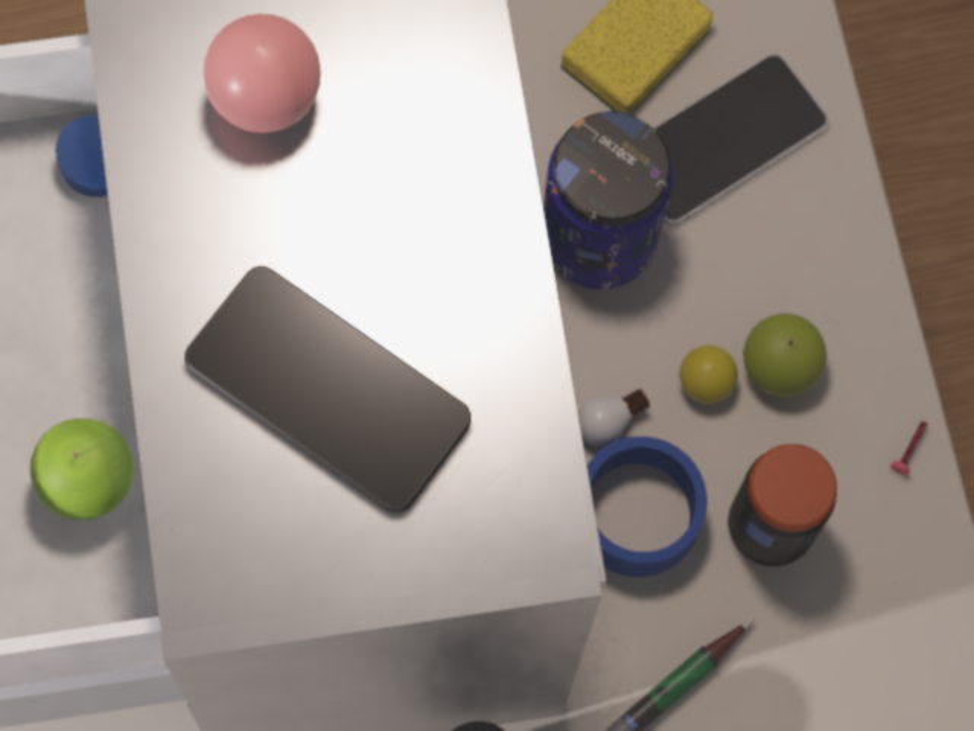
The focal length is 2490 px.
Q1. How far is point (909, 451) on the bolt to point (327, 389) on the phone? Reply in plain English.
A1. Somewhere around 0.59 m.

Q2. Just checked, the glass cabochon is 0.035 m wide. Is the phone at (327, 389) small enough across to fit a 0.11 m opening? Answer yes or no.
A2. Yes.

